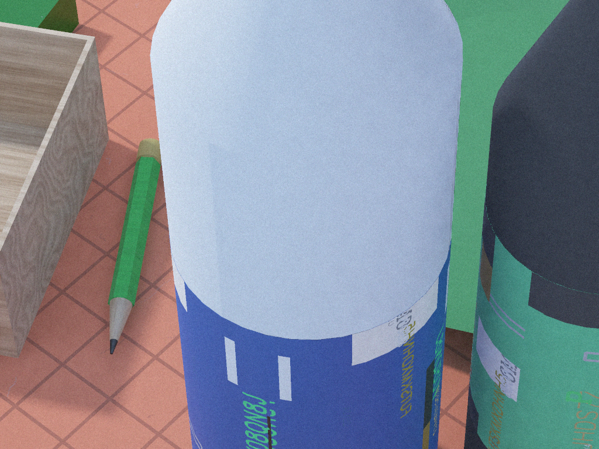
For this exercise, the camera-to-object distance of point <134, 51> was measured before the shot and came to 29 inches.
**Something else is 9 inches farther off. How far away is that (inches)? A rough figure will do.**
38

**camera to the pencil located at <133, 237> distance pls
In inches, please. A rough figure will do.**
26

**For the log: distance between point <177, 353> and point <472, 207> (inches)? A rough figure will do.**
5

